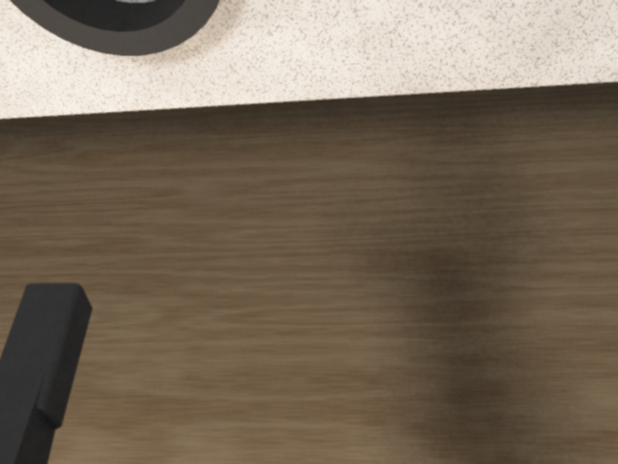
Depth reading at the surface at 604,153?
About 66.9 centimetres.
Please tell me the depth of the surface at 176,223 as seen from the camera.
About 67.5 centimetres.
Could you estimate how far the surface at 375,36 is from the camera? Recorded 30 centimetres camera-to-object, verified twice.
30 centimetres.
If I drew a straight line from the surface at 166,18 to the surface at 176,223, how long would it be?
About 47.4 centimetres.
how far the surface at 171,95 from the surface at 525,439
About 40.1 centimetres.
